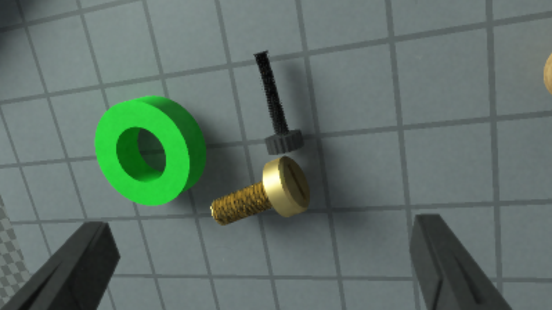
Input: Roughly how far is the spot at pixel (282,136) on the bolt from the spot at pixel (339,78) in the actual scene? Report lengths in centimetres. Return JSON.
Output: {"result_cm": 4}
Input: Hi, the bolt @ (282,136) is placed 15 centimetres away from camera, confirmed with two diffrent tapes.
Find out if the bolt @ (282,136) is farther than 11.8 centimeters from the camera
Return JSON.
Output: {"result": true}
